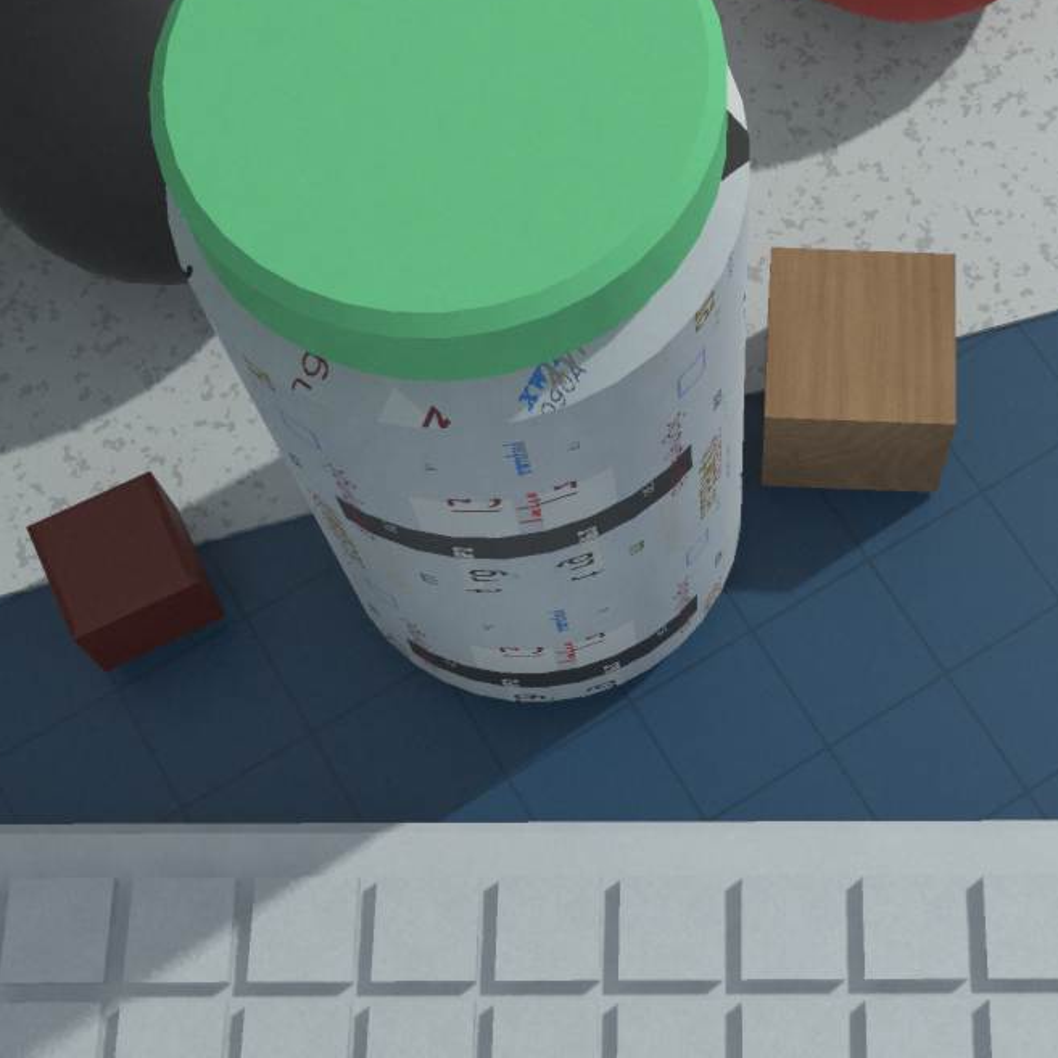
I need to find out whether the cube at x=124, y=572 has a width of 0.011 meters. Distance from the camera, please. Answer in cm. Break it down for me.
True span: about 2.3 cm
Opposite edges: (58, 603), (191, 542)
Apparent span = sqrt((191 - 58)^2 + (603 - 542)^2) = 146 px
Focal length: about 2040 px
Distance = focal length * true span / apparent span = 2040 * 2.3 / 146 = 32.1 cm
